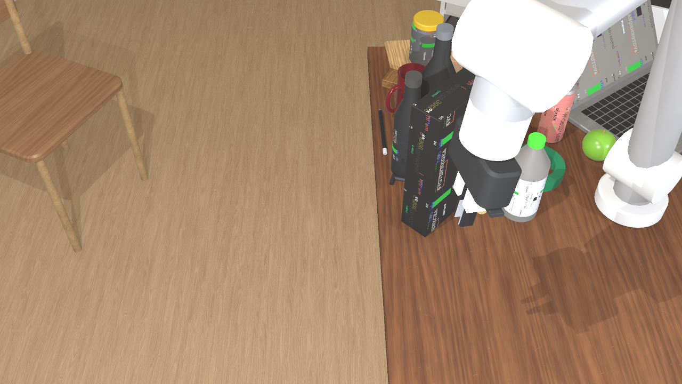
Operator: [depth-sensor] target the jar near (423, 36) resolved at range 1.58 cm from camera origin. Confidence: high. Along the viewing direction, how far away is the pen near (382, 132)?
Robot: Around 1.48 metres.
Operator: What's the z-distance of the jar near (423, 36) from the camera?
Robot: I think there's been a mix-up: it looks like 1.58 metres, not 1.58 cm.
